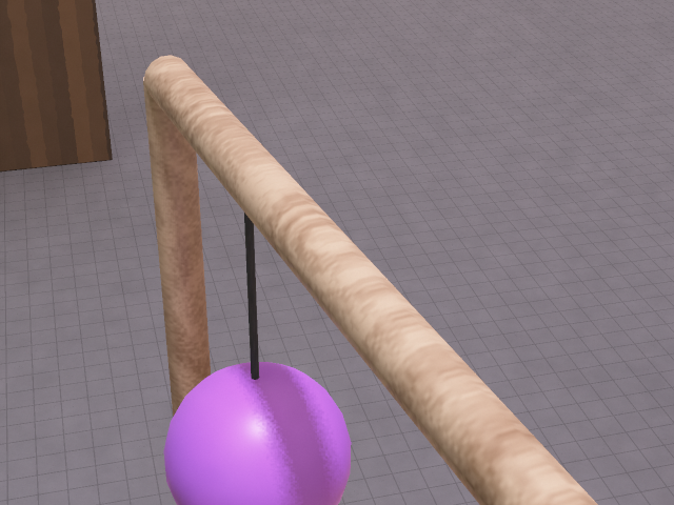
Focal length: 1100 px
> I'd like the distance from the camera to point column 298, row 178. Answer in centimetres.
265.5 centimetres
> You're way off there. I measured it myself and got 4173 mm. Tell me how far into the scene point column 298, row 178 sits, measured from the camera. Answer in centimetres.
417.3 centimetres
